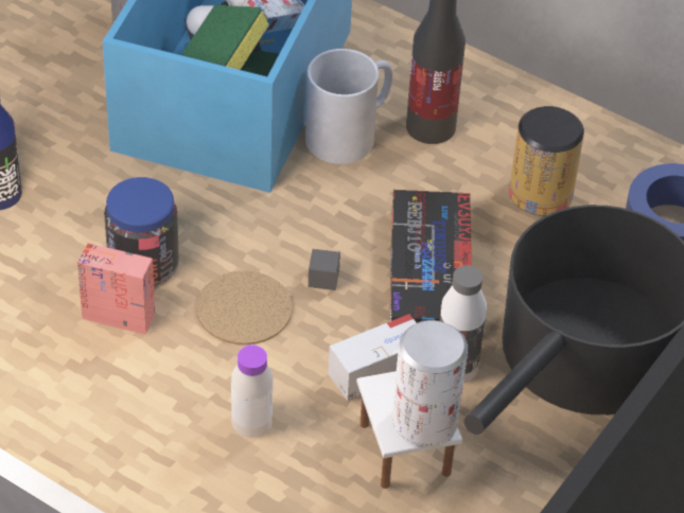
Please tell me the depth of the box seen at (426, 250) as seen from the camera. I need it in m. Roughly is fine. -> 2.2 m
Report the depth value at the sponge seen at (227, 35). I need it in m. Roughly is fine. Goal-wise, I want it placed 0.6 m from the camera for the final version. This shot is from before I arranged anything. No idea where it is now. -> 2.3 m
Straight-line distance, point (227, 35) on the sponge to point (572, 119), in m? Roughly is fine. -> 0.4 m
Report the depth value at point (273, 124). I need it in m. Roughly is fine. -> 2.2 m
